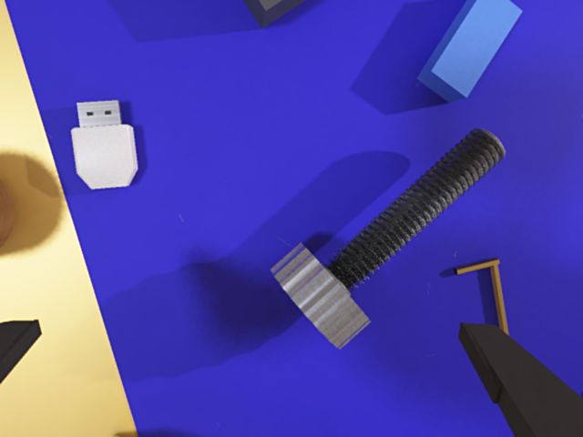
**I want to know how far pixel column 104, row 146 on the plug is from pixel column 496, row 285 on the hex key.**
approx 17 cm

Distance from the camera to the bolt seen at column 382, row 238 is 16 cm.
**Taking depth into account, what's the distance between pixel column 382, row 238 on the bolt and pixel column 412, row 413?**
9 cm

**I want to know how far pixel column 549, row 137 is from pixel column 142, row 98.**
It comes to 17 cm.

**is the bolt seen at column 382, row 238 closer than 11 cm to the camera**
nope

